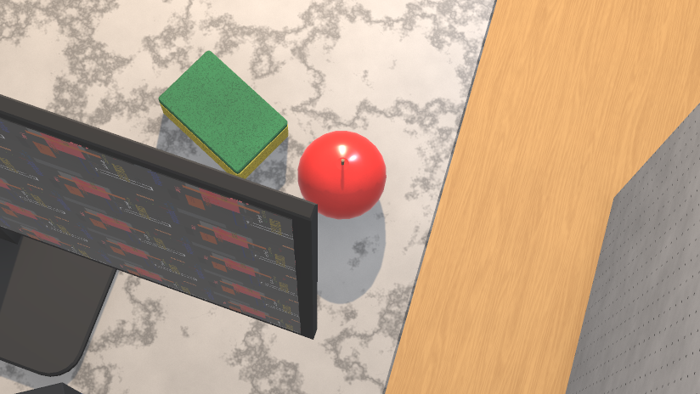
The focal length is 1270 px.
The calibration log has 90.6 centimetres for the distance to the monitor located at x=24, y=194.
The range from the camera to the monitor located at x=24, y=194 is 90.6 centimetres.
